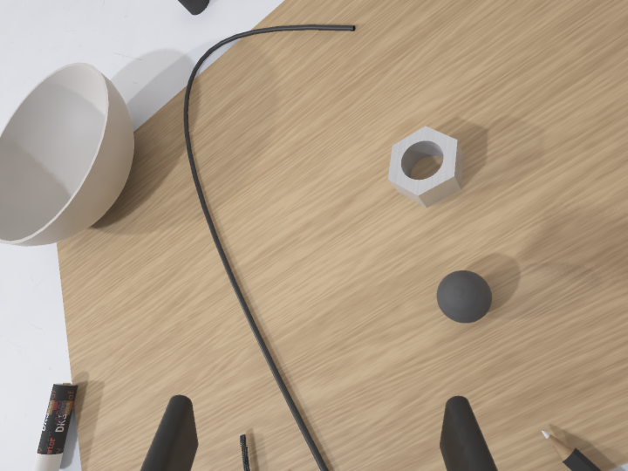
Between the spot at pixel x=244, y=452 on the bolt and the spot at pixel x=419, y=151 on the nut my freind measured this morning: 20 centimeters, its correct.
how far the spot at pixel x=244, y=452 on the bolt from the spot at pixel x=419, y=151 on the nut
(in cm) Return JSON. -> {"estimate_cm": 20}
